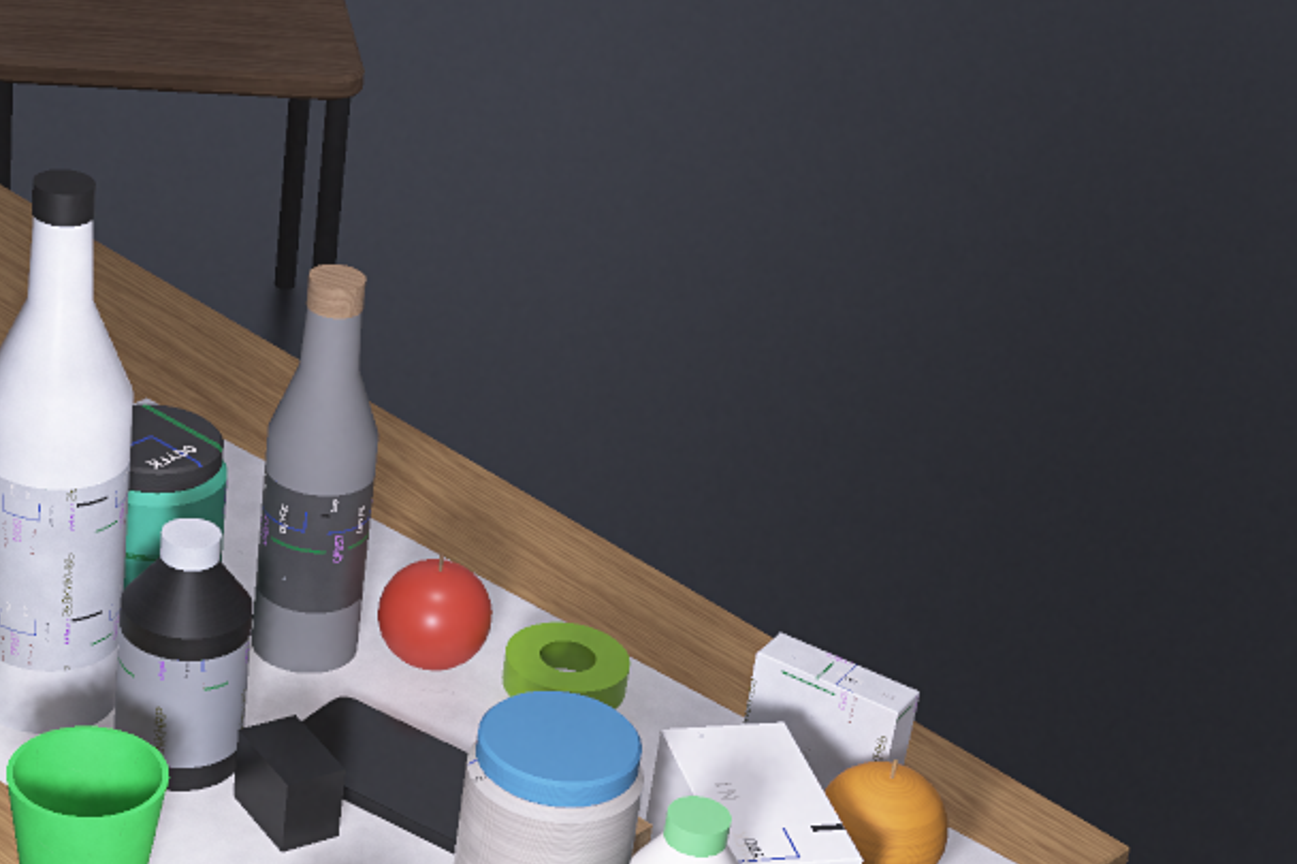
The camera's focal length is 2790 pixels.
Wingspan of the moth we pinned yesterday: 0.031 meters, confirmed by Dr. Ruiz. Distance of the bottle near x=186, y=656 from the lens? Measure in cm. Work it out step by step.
True span ≈ 6.6 cm
Edges: (117, 651), (247, 658)
Span in pixels = sqrt((247 - 117)^2 + (658 - 651)^2) = 130 px
Distance = focal length * true span / span in pixels = 2790 * 6.6 / 130 = 141.6 cm
